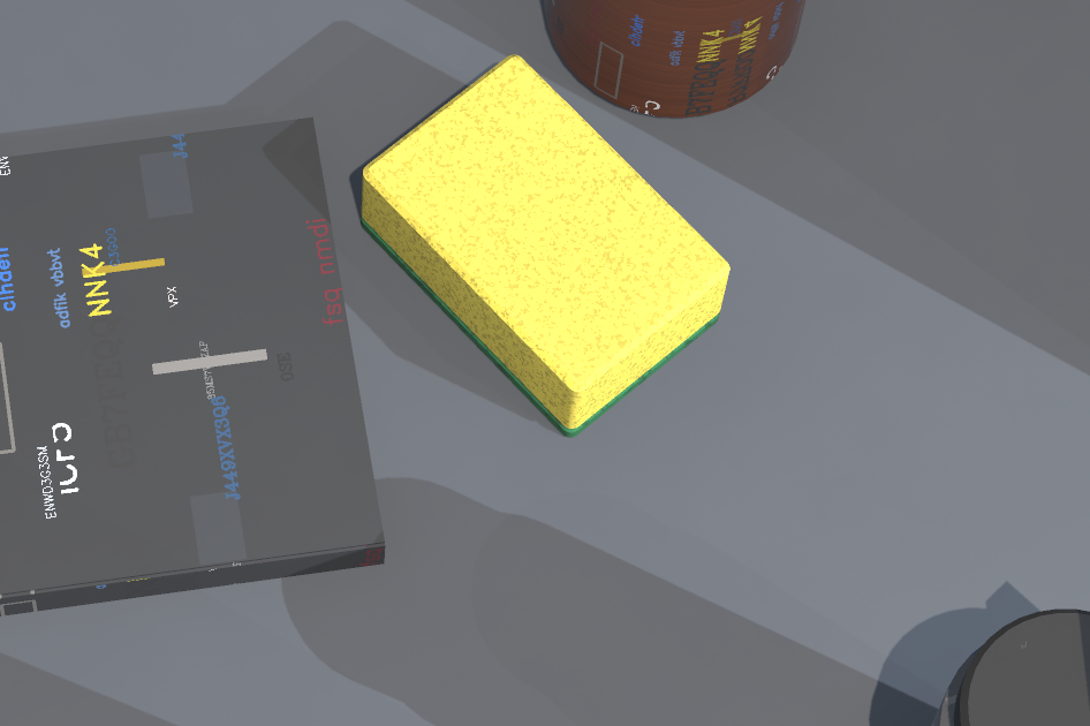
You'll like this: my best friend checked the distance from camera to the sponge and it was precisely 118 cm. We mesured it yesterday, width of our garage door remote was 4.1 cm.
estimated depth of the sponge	118 cm.
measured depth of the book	118 cm.
